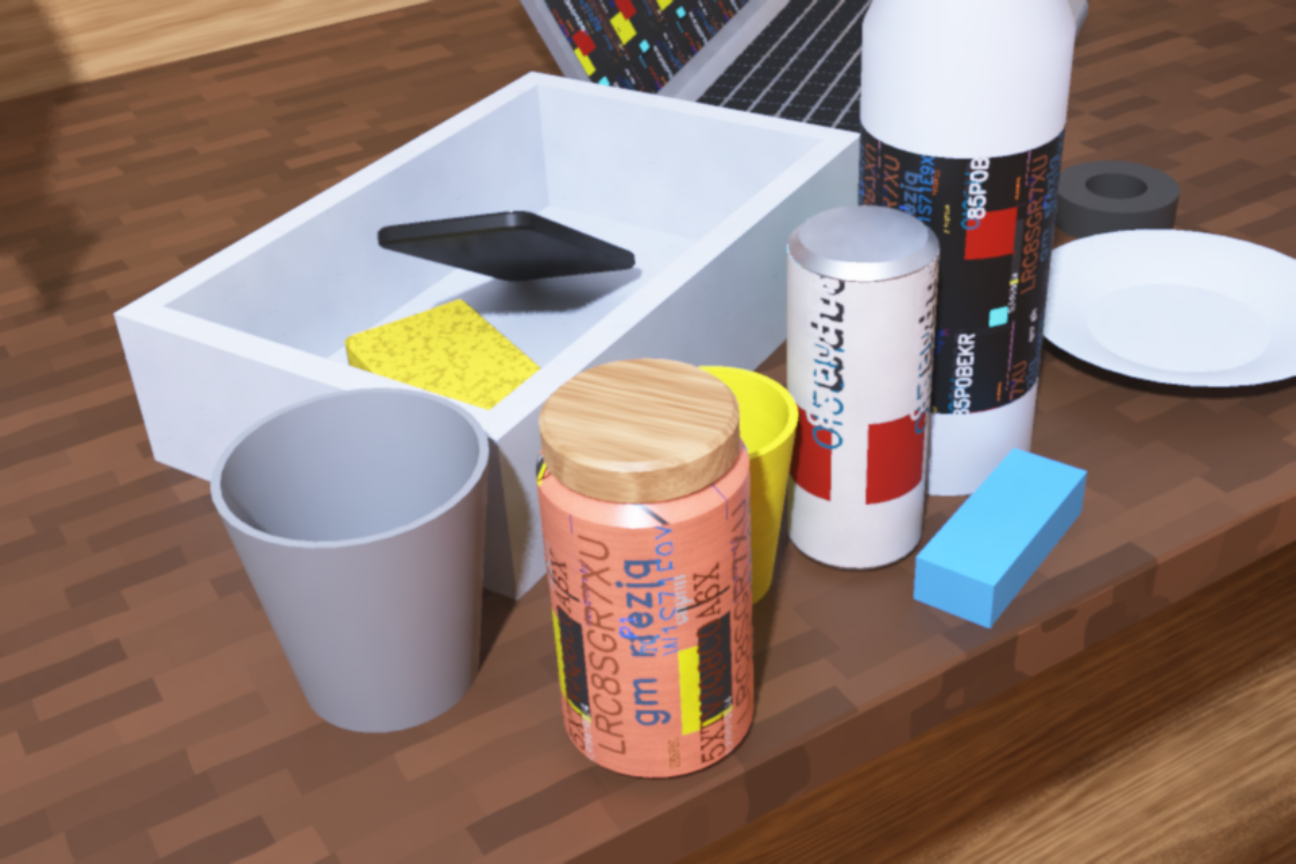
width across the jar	0.063 metres
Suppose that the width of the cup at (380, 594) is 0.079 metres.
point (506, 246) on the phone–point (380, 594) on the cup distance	0.23 metres
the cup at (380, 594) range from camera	0.478 metres
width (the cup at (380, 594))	0.079 metres
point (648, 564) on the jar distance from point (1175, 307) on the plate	0.386 metres
